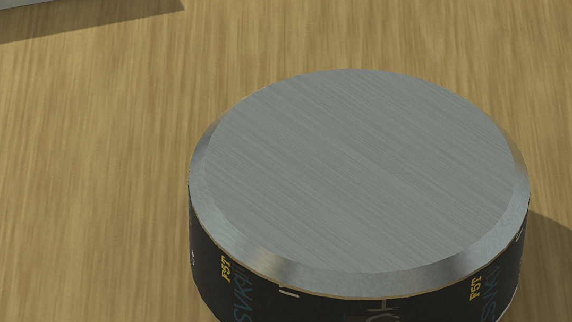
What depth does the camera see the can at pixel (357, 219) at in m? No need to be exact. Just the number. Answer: 0.48
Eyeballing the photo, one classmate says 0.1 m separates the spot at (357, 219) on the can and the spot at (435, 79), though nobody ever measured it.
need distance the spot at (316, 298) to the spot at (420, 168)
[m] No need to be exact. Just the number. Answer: 0.05
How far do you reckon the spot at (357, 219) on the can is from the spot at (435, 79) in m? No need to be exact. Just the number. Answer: 0.11
